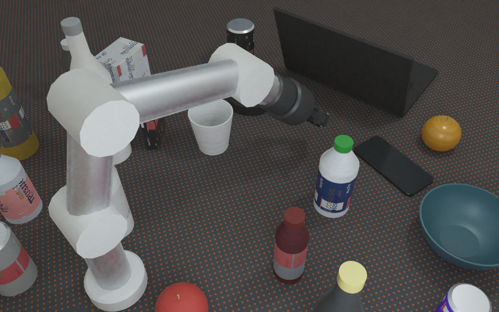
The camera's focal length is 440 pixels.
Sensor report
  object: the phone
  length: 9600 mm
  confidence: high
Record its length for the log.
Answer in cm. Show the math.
9600 mm can't be right, so I'll go by the picture.
Distance from the camera ≈ 89.1 cm
Opposite edges: (364, 142), (423, 189)
Size in the image = √((423 − 364)² + (189 − 142)²) = 75 px
Real size = distance from the camera × size in the image / focal length = 89.1 × 75 / 440 = 15.2 cm
